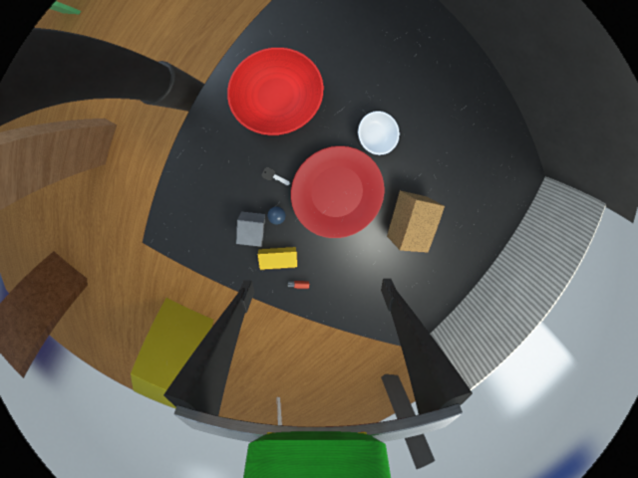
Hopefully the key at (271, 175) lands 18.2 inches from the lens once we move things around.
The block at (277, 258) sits 17.9 inches from the camera.
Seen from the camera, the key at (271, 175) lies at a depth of 15.5 inches.
